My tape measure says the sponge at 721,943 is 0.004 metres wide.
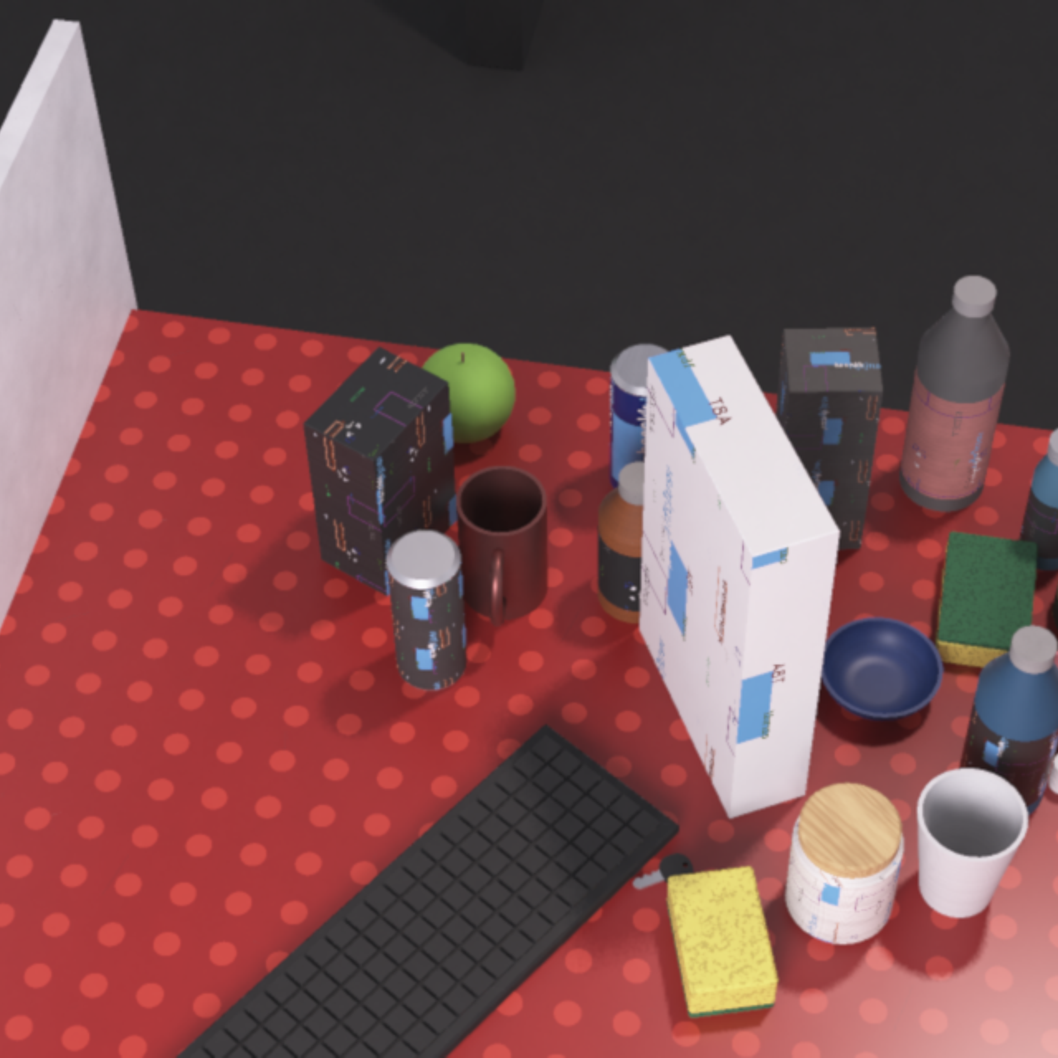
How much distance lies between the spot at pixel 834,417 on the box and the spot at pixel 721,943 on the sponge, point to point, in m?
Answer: Looks like 0.4 metres.
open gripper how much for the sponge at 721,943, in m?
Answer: That 0.004 metres doesn't fit this picture. I'd estimate 0.06 metres.
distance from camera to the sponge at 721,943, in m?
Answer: Estimated at 1.65 metres.
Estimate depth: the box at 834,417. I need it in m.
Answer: Looks like 1.79 metres.
